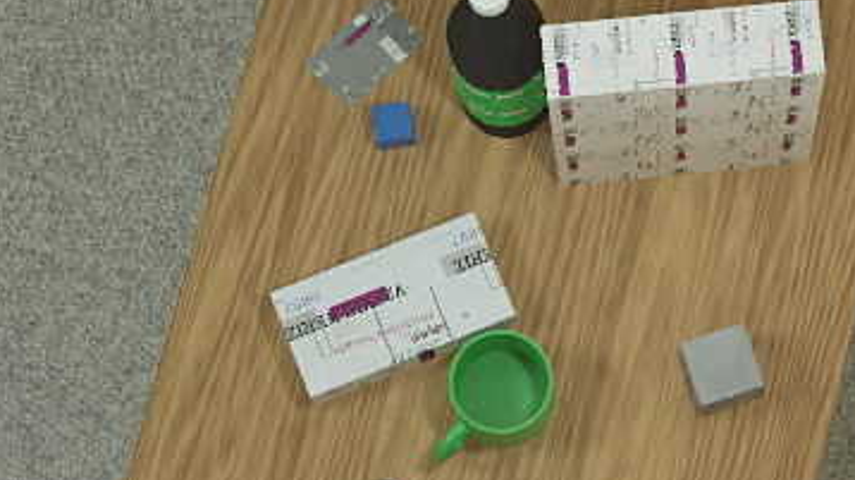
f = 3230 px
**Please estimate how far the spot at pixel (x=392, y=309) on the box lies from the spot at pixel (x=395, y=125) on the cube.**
Looks like 0.15 metres.

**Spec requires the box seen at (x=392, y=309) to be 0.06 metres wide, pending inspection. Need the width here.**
About 0.09 metres.

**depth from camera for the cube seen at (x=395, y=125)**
I'd estimate 2.6 metres.

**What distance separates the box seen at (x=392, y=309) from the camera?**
Approximately 2.56 metres.

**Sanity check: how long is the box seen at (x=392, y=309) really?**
I'd put the box seen at (x=392, y=309) at 0.17 metres.

